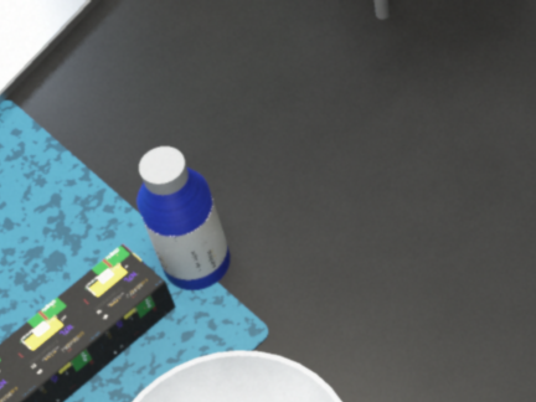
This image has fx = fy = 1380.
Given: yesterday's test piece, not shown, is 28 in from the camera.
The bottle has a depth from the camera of 36.3 in.
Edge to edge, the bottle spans 1.9 in.
